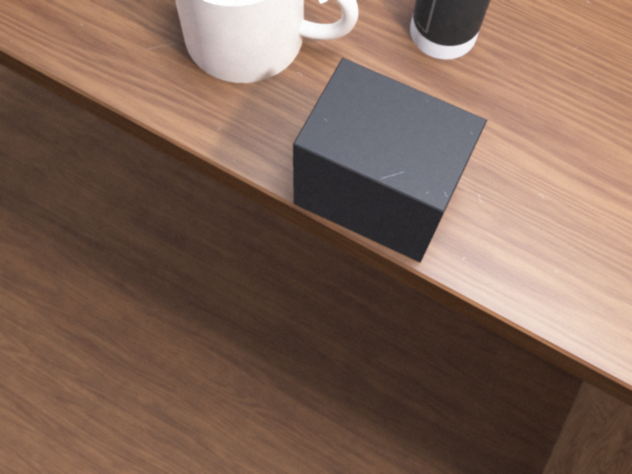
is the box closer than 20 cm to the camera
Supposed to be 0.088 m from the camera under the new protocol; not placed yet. No.
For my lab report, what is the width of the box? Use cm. My estimate is 8.7 cm.
